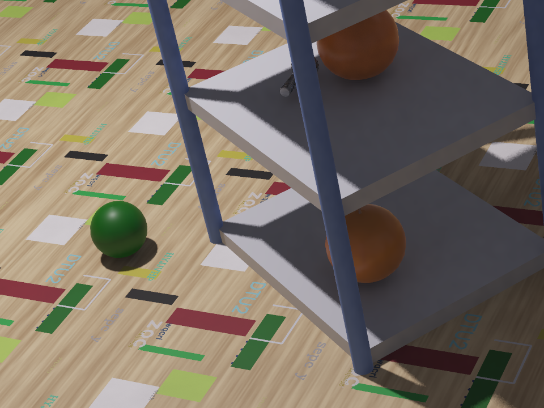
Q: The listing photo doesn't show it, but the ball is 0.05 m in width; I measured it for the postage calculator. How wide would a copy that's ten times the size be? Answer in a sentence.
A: Going by the figure you gave, it's 0.5 m.
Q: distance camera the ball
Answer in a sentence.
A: The z-distance from the camera to the ball is 1.19 m.
